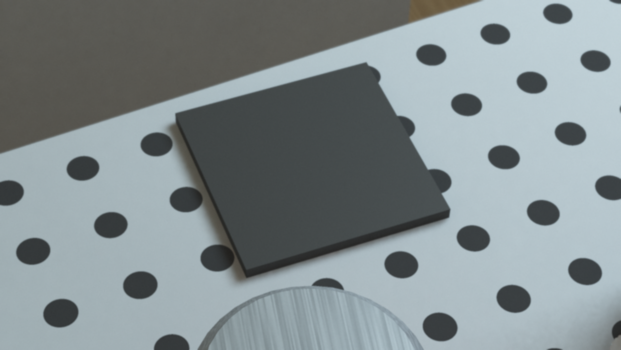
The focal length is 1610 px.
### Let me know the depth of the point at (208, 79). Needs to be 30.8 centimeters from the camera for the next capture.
102.3 centimeters

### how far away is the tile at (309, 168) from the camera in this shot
66.9 centimeters

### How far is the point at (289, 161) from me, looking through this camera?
67.1 centimeters

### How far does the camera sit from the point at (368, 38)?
72.7 centimeters

